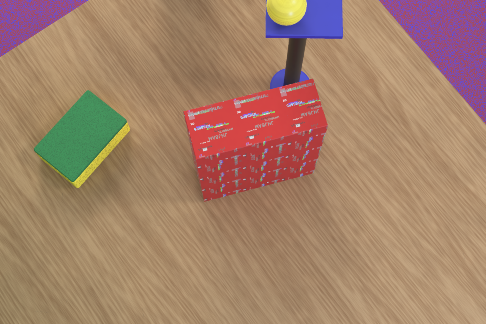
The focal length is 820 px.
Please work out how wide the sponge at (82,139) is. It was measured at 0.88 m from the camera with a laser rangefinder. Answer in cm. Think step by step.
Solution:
Depth ≈ 88.0 cm (from the question)
Edge pixels: (60, 119), (104, 158)
Apparent span = √((104 − 60)² + (158 − 119)²) = 59 px
True span = depth × apparent span ÷ focal length = 88.0 × 59 ÷ 820 = 6.3 cm
